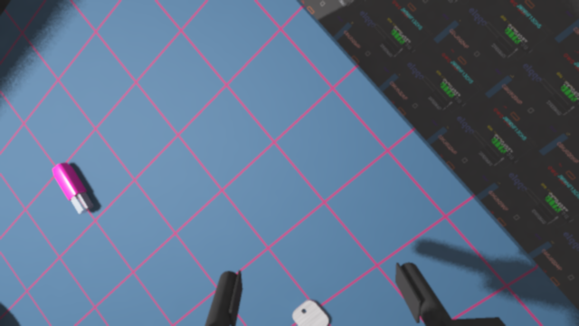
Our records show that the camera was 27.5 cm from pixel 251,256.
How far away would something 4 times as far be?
110 cm
